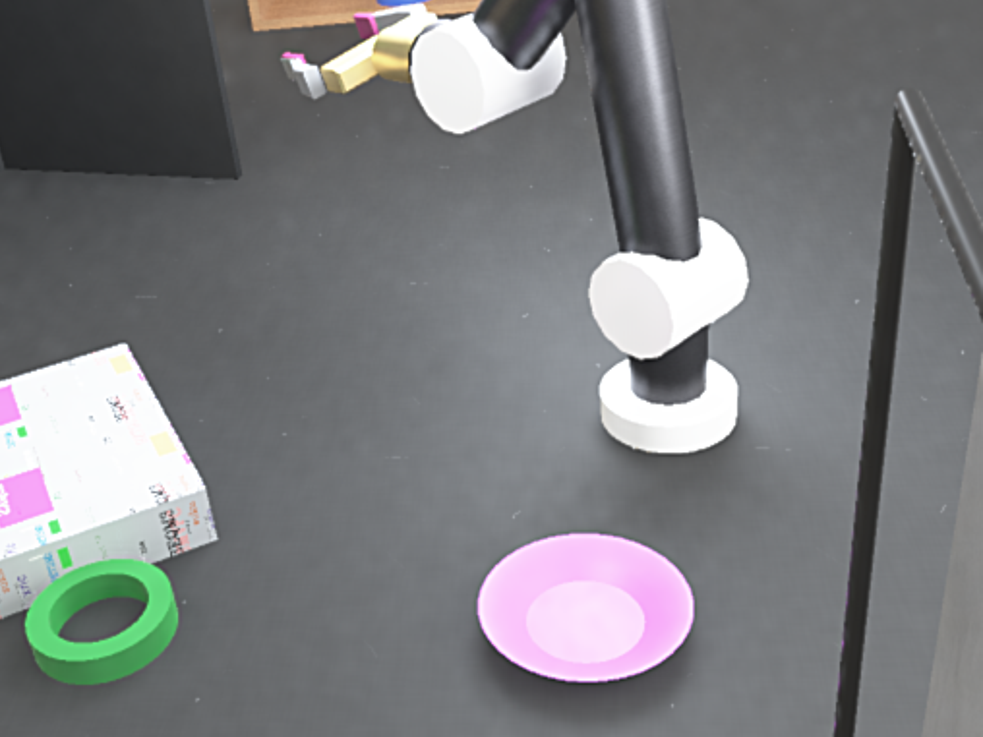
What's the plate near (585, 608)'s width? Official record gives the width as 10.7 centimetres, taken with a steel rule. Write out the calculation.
True size ≈ 10.7 cm (your figure)
Answer: 10.7 cm
